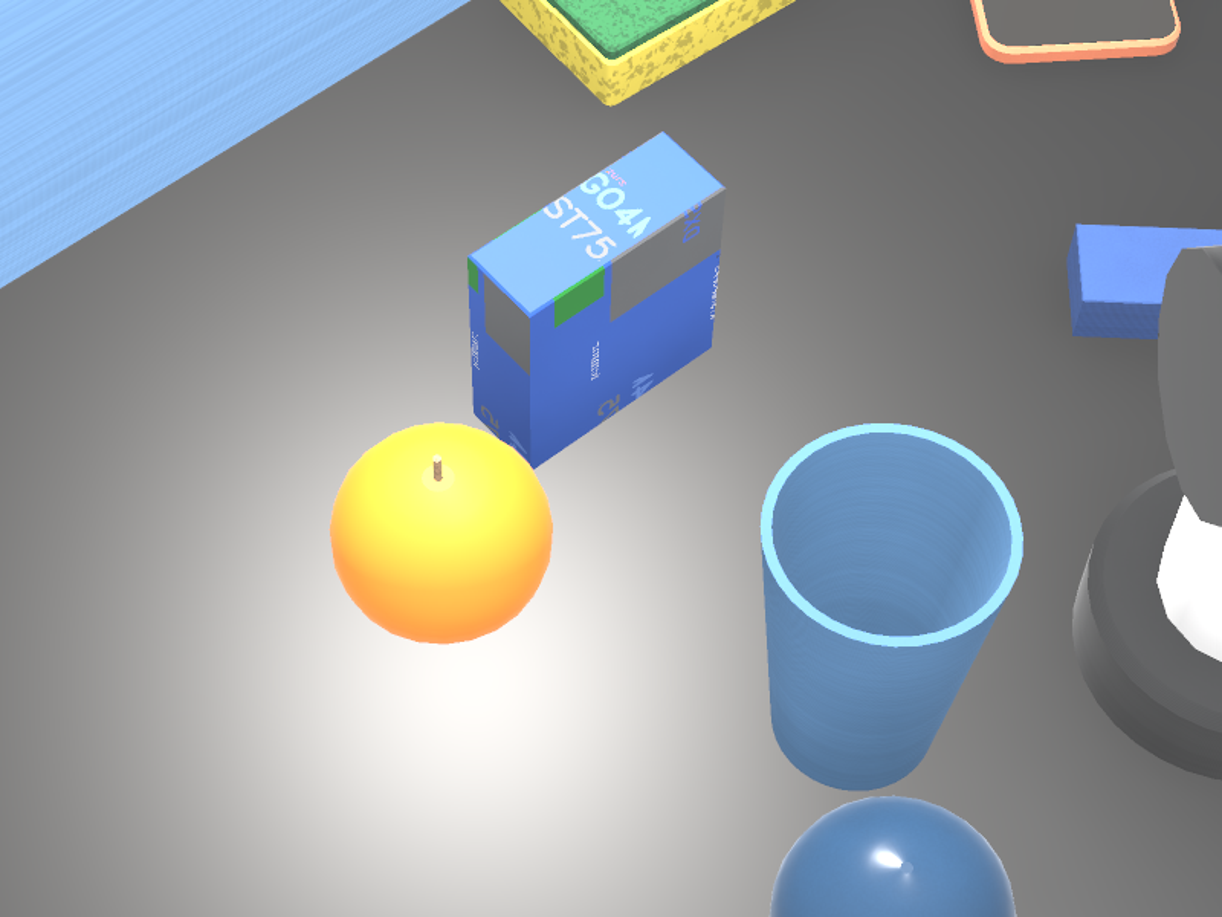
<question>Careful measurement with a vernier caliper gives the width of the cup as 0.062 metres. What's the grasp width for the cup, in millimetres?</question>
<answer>62 millimeters.</answer>
